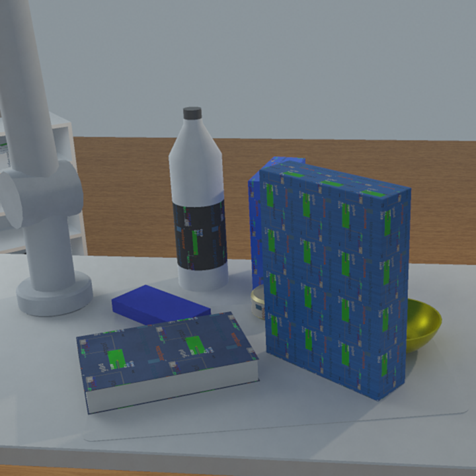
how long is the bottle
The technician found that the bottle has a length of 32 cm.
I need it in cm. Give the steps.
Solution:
Physical size: about 32.0 cm (your figure)
So the length is 32.0 cm.
